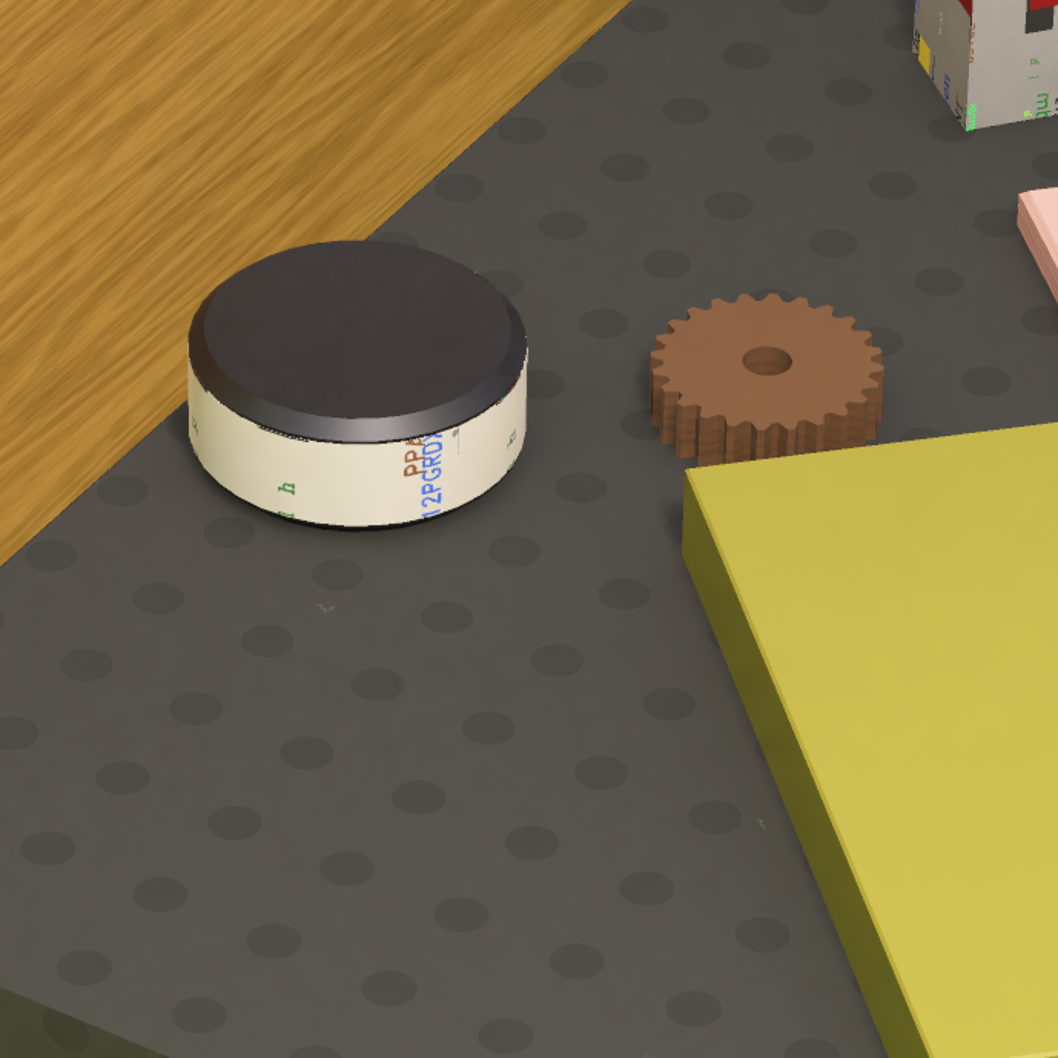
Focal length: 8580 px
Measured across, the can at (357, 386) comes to 0.3 ft.
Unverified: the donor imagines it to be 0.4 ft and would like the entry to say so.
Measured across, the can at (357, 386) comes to 0.3 ft.
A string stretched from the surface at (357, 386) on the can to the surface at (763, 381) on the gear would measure 0.4 ft.
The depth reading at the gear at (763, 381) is 7.1 ft.
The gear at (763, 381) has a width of 0.2 ft.
